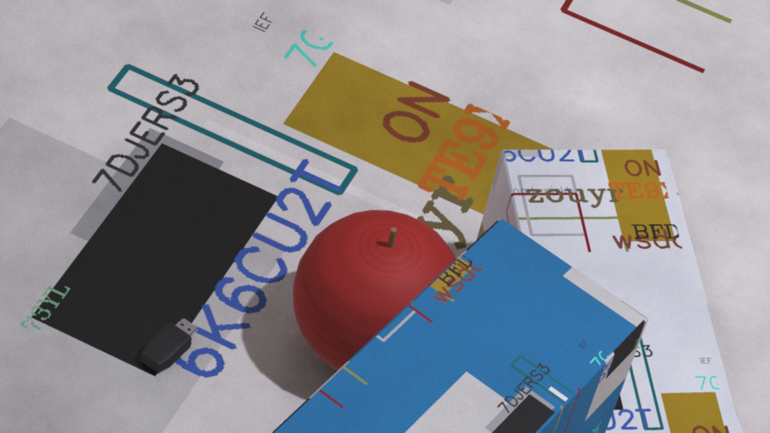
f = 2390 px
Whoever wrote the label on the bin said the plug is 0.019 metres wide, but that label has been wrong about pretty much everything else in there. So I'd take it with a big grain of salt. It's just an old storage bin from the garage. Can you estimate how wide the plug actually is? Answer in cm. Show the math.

Depth ≈ 98.9 cm
Edge pixels: (158, 332), (180, 356)
Apparent size = √((180 − 158)² + (356 − 332)²) = 33 px
True size = depth × apparent size ÷ focal length = 98.9 × 33 ÷ 2390 = 1.4 cm
